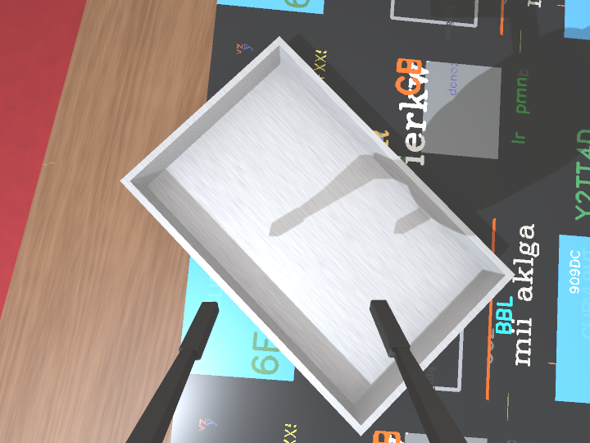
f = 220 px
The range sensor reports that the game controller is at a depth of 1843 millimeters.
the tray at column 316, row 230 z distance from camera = 173 millimeters
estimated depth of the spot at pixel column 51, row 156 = 176 millimeters
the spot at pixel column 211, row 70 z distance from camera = 181 millimeters
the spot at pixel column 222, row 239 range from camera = 172 millimeters
